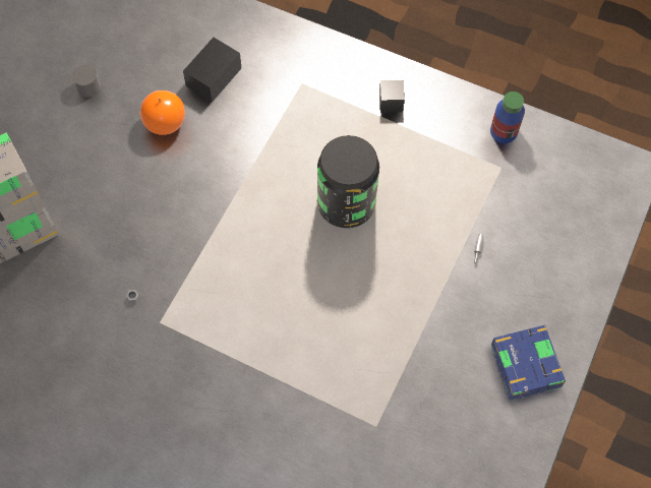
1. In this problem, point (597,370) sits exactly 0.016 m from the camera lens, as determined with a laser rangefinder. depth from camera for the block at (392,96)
I'd say 1.67 m.
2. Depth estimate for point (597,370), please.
0.016 m can't be right. It looks like about 2.42 m.
